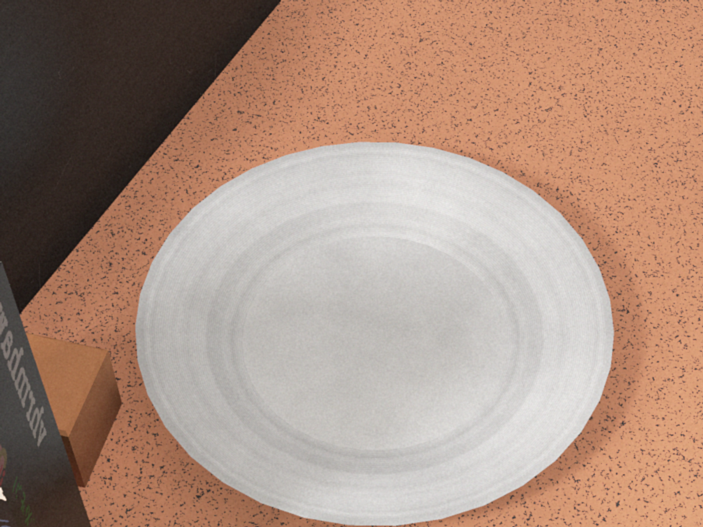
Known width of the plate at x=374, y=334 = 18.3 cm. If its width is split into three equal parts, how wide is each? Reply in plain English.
It works out to 6.1 cm.

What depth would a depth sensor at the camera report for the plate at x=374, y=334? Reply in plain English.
53.3 cm from the camera.

